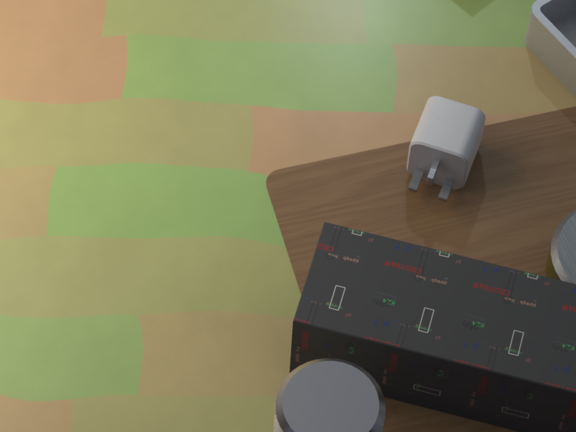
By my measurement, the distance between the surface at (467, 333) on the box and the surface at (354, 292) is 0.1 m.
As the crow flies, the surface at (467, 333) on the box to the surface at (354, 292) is 0.1 m.
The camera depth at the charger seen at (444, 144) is 1.9 m.
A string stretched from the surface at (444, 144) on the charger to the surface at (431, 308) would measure 0.19 m.
